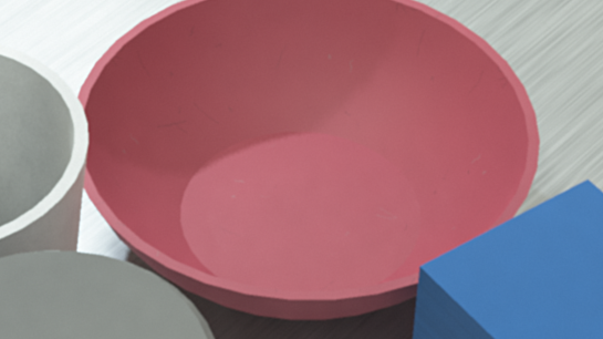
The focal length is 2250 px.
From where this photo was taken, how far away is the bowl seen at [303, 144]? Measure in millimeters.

650

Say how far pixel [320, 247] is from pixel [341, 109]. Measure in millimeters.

52

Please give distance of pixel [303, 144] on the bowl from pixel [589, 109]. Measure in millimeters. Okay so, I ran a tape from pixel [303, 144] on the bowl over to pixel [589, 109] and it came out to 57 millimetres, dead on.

57

